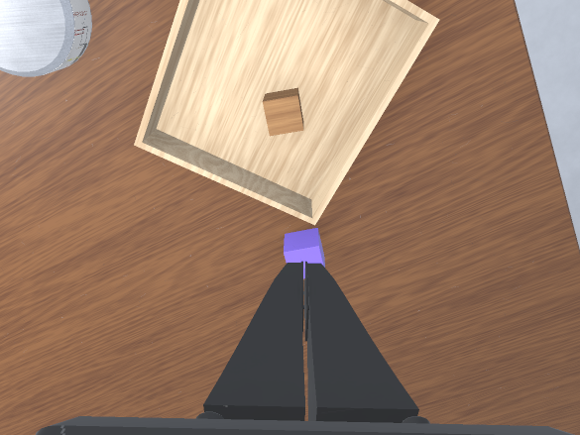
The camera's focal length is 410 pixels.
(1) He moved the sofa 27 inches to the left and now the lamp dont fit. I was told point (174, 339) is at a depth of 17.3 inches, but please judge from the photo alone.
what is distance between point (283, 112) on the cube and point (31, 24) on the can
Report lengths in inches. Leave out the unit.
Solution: 7
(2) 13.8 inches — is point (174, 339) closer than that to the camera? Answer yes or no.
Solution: no
